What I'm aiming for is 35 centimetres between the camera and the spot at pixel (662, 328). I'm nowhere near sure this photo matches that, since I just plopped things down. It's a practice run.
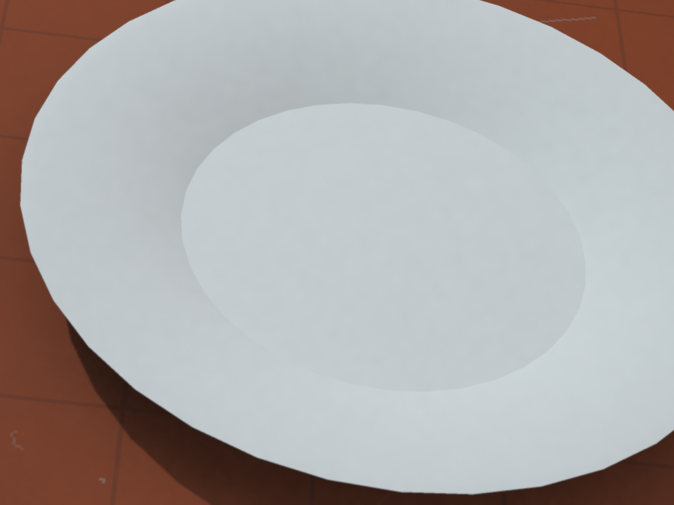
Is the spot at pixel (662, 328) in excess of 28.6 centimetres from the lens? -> yep
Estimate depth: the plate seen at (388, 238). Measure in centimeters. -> Approximately 45.7 centimetres.
